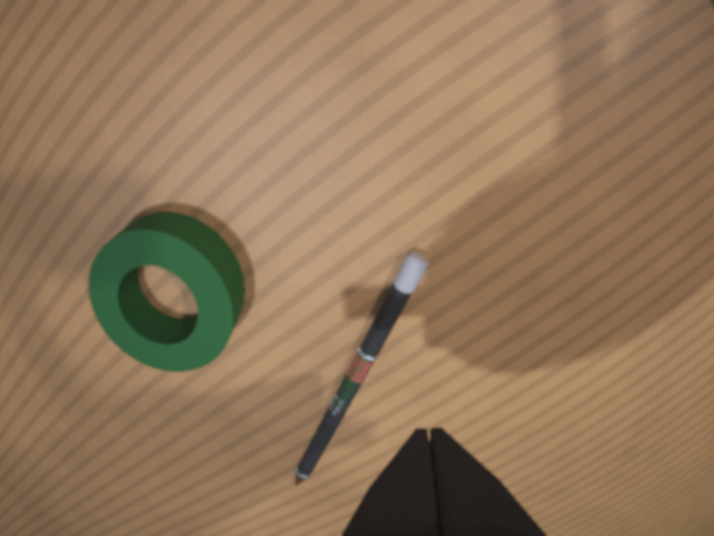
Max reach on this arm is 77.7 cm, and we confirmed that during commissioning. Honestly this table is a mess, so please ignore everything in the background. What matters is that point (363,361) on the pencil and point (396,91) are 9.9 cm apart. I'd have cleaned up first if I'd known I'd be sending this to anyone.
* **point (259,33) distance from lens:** 13.3 cm.
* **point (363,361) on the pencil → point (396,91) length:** 9.9 cm.
